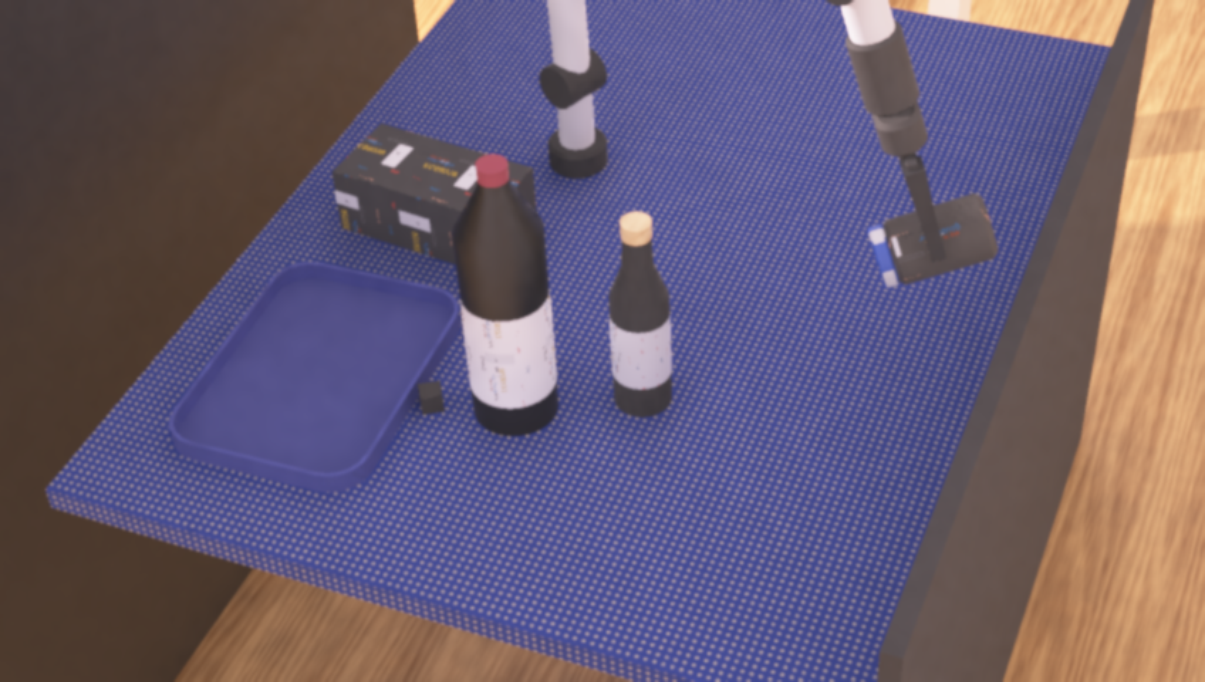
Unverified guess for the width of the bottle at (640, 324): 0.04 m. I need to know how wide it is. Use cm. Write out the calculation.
Distance ≈ 191.5 cm
Endpoints: (610, 316), (670, 313)
Size in the image = √((670 − 610)² + (316 − 313)²) = 60 px
Focal length ≈ 1960 px
Physical size = distance × size in the image / focal length = 191.5 × 60 / 1960 = 5.9 cm
